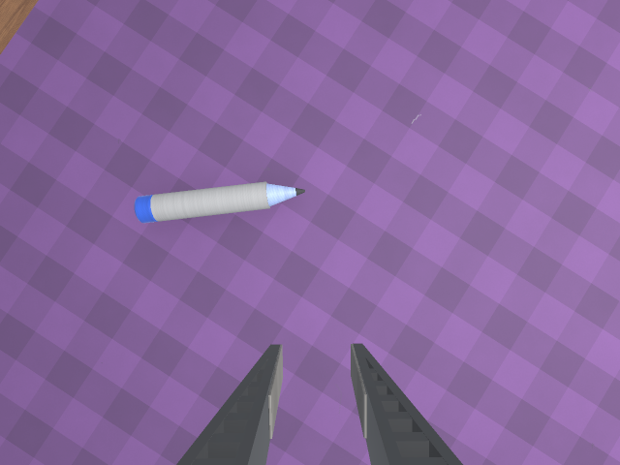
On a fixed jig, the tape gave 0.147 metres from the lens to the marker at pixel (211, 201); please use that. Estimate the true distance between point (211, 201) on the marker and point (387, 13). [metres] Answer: 0.124
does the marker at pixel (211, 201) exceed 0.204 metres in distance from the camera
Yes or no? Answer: No.
